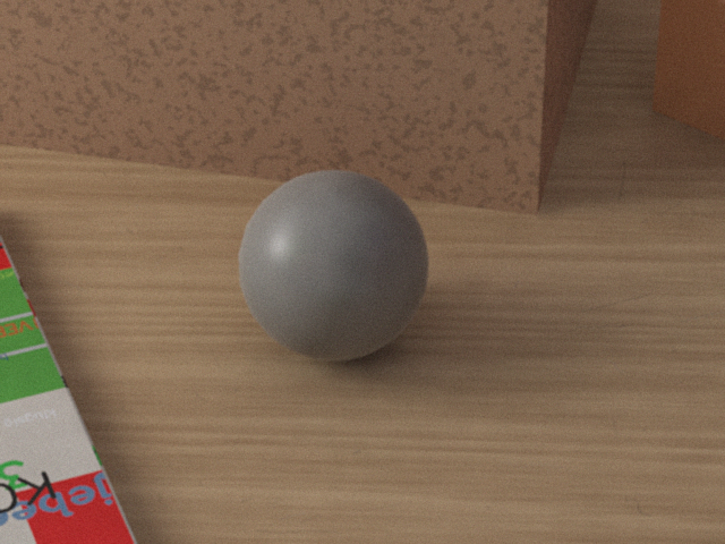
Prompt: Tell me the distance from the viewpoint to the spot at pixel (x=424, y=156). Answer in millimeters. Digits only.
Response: 827

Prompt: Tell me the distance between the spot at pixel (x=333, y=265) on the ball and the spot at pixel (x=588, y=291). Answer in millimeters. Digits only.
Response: 101

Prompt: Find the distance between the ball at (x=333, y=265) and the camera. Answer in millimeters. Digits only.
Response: 739

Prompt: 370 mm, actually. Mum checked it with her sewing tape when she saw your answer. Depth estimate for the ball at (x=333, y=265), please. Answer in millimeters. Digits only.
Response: 370

